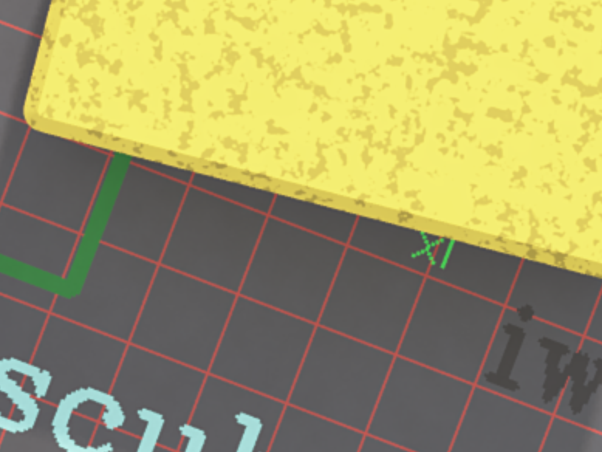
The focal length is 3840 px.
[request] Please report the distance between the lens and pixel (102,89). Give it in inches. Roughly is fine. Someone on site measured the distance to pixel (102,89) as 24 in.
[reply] 24 in.
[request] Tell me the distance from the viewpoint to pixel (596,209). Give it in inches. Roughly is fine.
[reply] Approximately 24 in.
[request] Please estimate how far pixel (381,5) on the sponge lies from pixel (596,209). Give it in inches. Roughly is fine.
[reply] Approximately 2 in.
